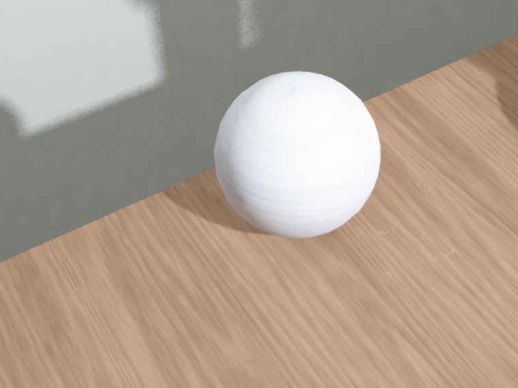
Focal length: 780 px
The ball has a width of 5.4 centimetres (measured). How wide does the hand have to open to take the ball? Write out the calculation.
Physical size = 5.4 cm (given)
No estimate is needed, so the answer is 5.4 cm.
